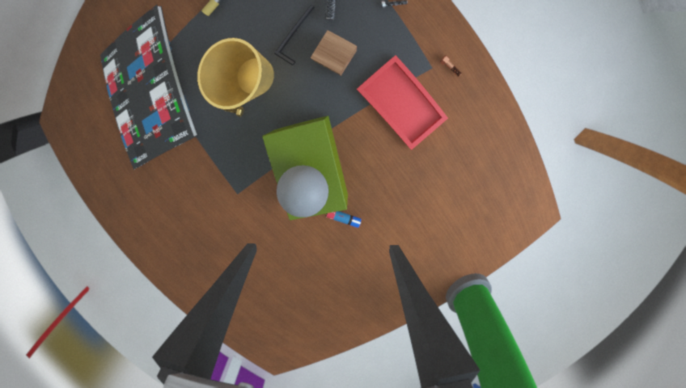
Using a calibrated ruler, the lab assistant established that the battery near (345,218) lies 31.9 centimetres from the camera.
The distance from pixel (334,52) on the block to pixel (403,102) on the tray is 9.4 centimetres.
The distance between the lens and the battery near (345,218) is 31.9 centimetres.
